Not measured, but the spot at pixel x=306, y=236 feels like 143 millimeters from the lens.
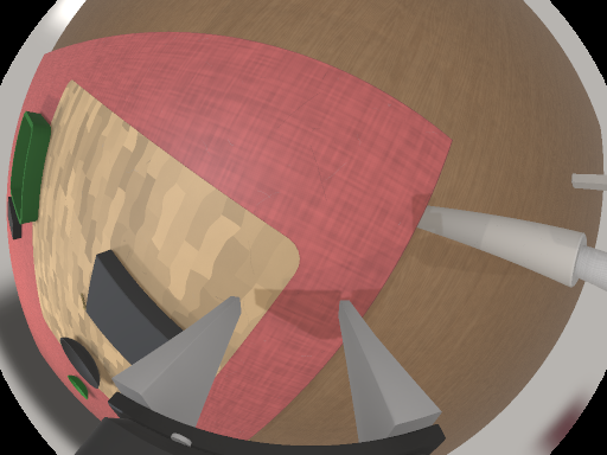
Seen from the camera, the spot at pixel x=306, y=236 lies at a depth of 126 millimeters.
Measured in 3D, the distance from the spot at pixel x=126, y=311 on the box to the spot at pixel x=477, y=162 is 1264 millimeters.
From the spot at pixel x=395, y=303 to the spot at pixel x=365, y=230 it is 917 millimeters.
